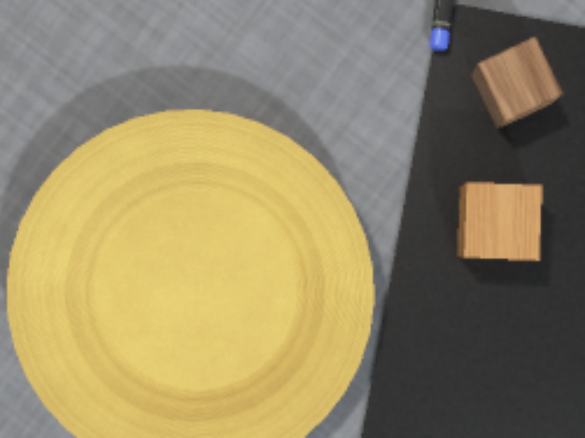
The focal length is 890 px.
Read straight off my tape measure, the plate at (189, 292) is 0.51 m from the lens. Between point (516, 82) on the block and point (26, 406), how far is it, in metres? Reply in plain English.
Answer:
Straight line: 0.329 m.
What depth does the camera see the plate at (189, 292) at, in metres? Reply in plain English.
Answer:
The stated value is 0.51 m.
